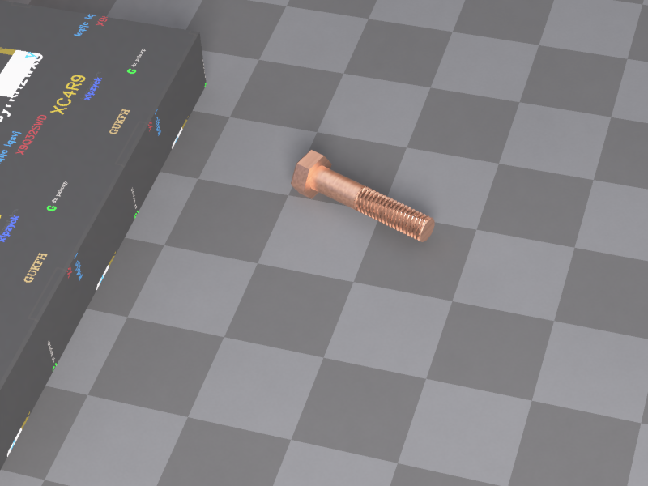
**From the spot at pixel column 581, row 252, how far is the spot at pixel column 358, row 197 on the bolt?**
6.8 cm

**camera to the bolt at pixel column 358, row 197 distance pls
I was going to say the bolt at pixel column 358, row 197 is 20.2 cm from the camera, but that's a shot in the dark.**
49.1 cm

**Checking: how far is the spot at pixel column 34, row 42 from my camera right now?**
52.5 cm

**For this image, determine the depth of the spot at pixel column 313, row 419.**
44.5 cm

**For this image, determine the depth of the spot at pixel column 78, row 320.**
47.2 cm

